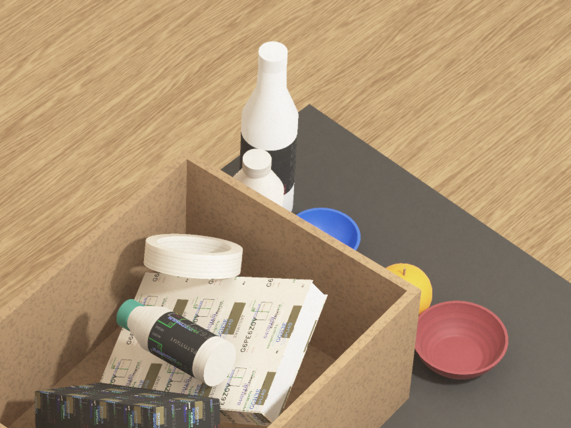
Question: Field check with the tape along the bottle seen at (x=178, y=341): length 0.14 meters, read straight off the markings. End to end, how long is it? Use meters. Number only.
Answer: 0.14

